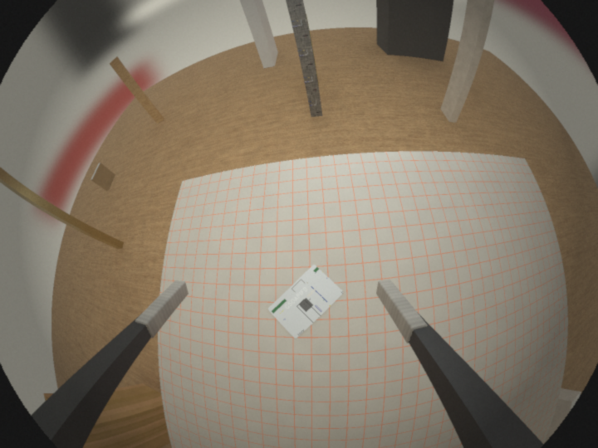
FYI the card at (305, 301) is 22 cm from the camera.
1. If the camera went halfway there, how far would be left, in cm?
11 cm
